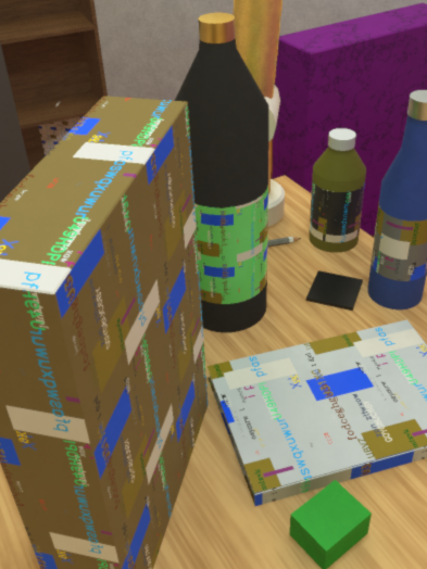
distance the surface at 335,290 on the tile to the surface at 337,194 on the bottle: 0.11 metres.
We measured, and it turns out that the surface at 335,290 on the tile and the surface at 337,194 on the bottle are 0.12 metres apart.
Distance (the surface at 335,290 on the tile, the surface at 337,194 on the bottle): 0.12 metres.
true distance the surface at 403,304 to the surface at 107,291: 0.493 metres.
